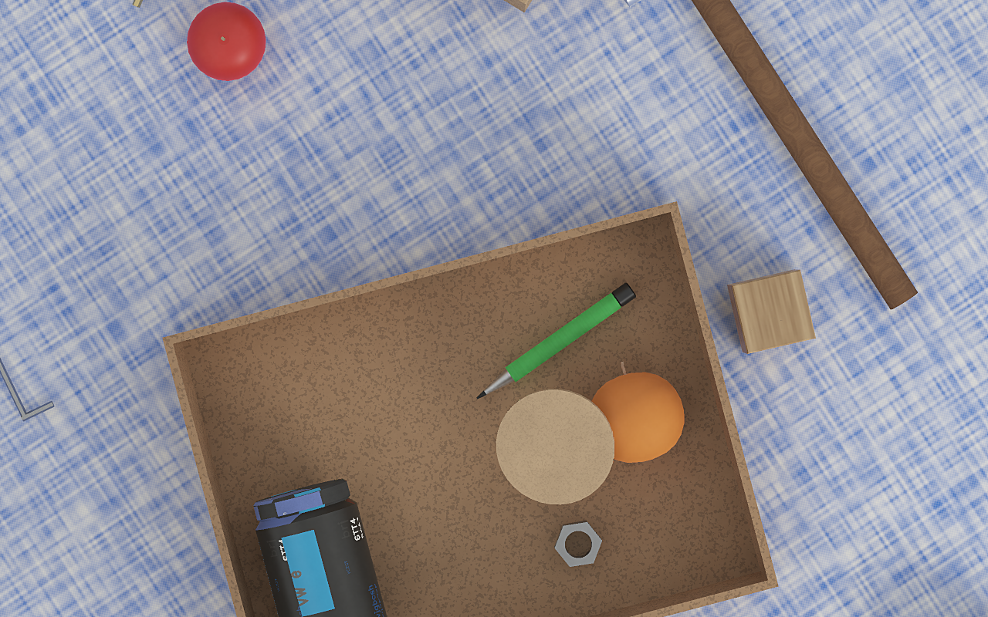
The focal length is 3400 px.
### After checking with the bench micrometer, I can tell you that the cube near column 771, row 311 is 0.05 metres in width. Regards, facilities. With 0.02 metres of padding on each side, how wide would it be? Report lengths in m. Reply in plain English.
That comes to 0.09 metres.

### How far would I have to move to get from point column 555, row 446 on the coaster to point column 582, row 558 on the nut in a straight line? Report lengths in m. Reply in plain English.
0.09 metres

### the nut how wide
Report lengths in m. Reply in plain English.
0.03 metres wide.

